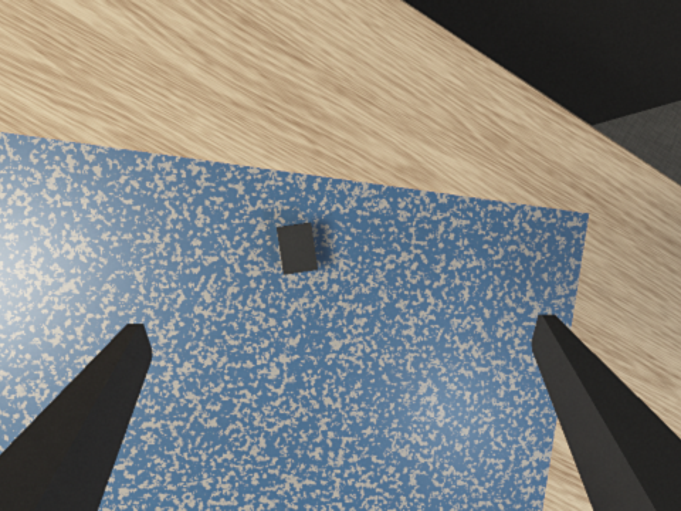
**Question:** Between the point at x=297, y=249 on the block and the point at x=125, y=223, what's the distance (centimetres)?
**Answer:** 12.1

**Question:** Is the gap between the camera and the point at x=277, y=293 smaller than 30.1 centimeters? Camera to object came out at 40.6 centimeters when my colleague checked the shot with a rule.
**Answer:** no

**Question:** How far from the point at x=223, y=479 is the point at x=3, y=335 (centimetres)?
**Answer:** 20.1

